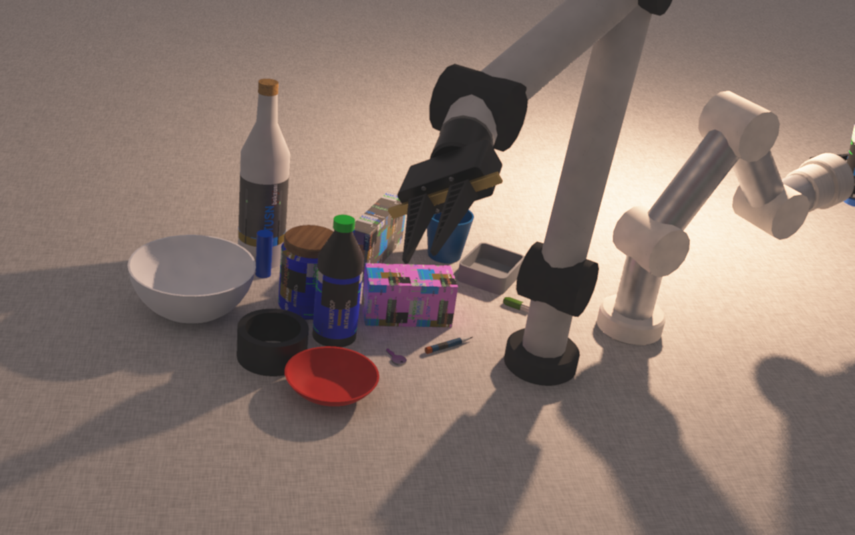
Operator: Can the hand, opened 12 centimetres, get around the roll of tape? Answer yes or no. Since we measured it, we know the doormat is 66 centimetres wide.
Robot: Yes
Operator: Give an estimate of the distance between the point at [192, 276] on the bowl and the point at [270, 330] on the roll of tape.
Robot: About 19 centimetres
